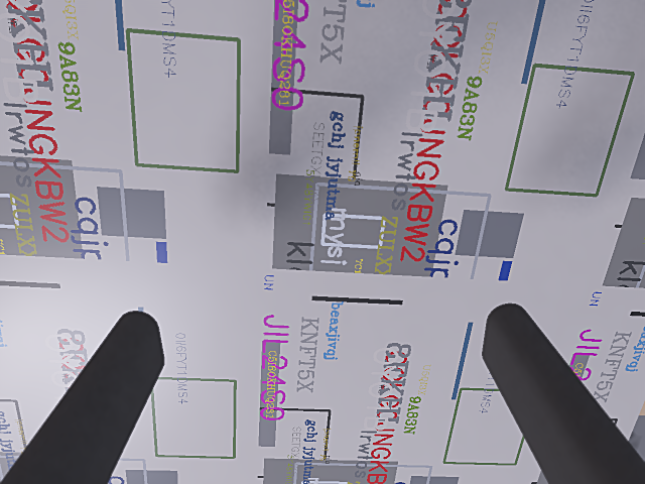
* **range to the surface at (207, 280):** 0.16m
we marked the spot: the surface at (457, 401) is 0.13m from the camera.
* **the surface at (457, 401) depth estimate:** 0.13m
